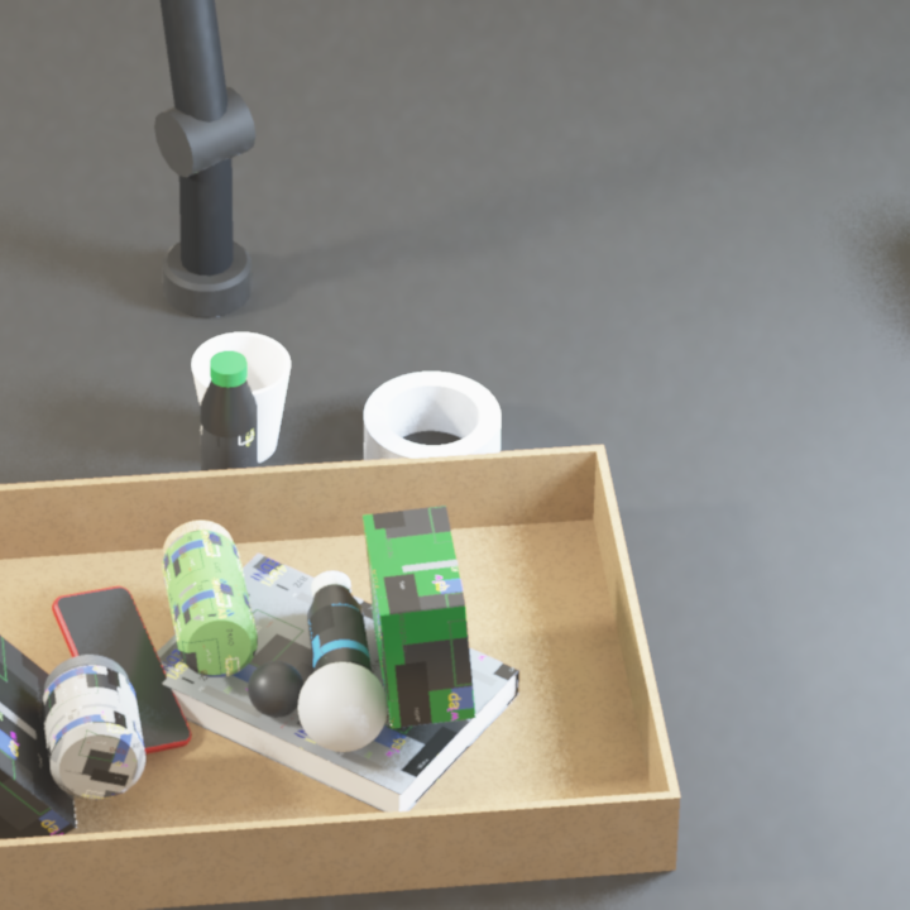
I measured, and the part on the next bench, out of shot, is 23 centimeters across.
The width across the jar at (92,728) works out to 7 centimeters.
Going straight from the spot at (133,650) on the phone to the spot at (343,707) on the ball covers 20 centimeters.
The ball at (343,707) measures 6 centimeters across.
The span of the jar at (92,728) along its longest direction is 11 centimeters.
